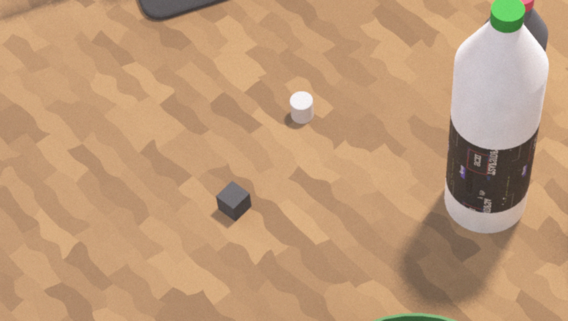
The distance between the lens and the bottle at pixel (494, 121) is 122 cm.
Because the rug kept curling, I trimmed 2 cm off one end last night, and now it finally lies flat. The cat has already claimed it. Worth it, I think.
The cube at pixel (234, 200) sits 139 cm from the camera.
